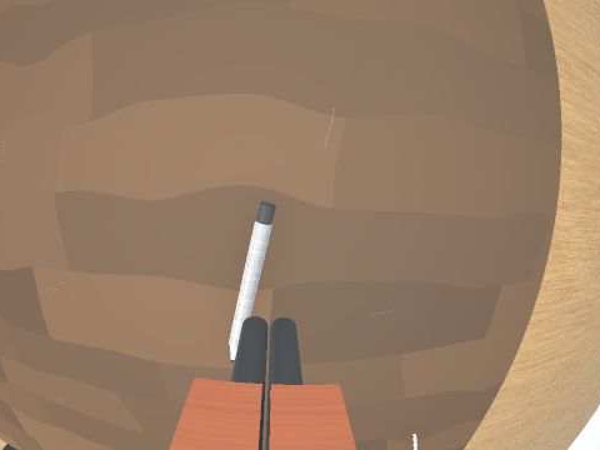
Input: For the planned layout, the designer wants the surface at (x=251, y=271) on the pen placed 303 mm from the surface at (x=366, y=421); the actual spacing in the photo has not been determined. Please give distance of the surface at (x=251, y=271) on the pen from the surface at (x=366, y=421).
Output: About 176 mm.
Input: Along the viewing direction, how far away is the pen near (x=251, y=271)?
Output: About 161 mm.
